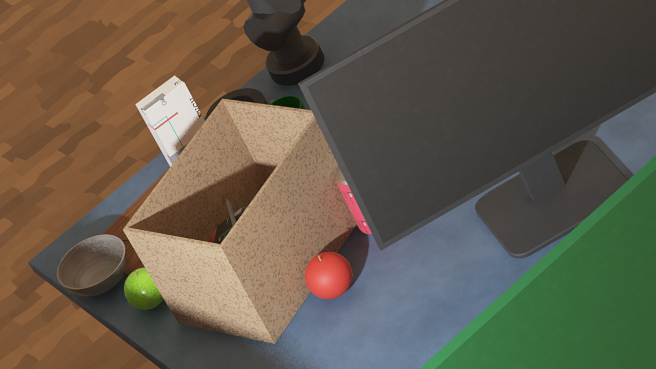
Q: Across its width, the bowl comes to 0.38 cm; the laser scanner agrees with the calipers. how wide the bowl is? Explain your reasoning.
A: 0.38 cm can't be right, so I'll go by the picture.
Distance ≈ 368.3 cm
Opposite edges: (60, 283), (125, 250)
Span in the image = √((125 - 60)² + (283 - 250)²) = 73 px
Focal length ≈ 2190 px
True span = distance · span in the image / focal length = 368.3 · 73 / 2190 = 12.3 cm
